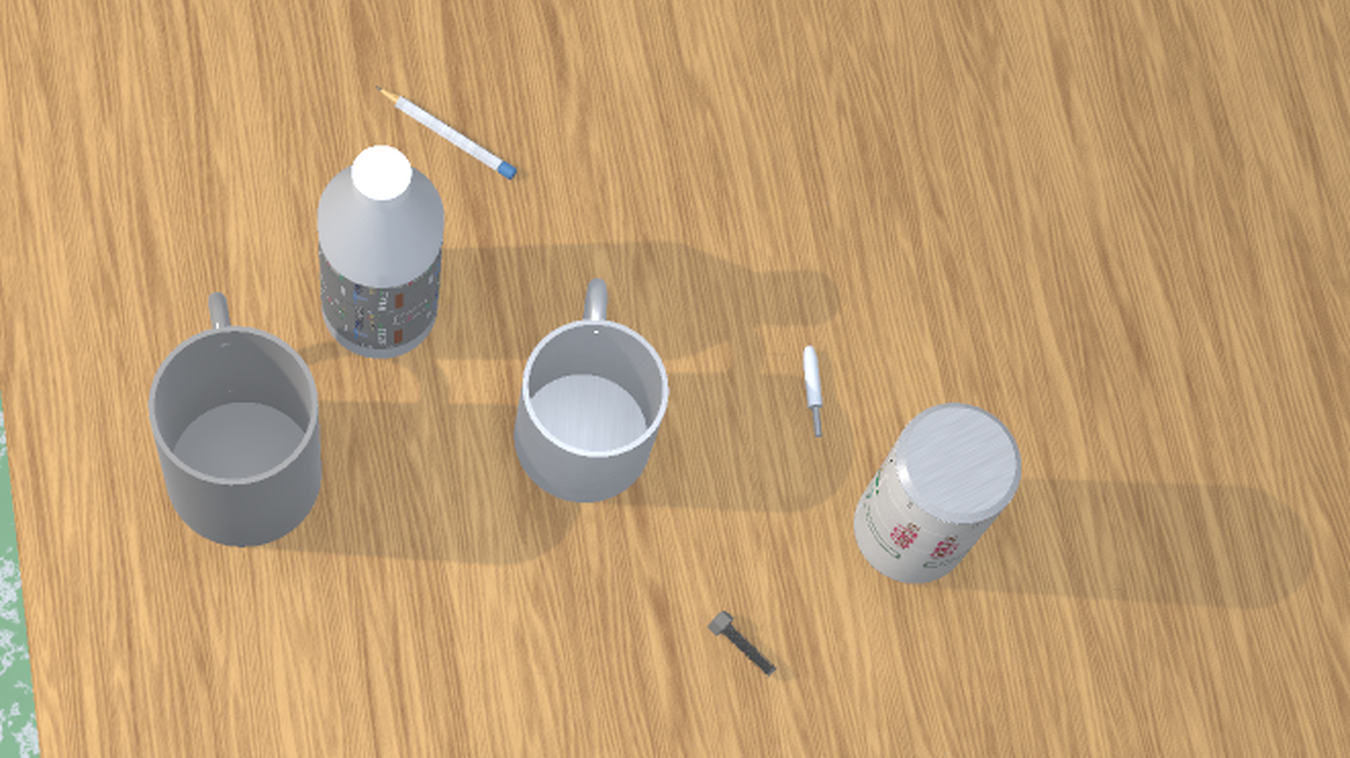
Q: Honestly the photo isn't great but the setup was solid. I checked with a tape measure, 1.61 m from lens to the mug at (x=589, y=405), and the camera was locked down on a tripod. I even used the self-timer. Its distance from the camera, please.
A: 1.61 m.
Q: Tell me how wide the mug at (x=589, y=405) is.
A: Approximately 0.09 m.
